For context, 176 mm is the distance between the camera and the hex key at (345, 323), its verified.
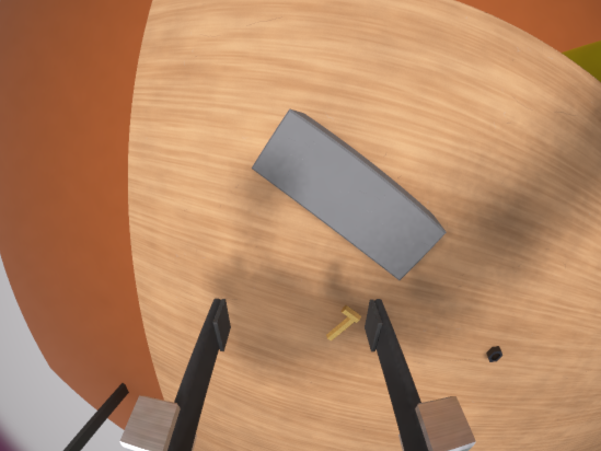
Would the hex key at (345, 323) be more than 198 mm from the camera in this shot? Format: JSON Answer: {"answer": false}
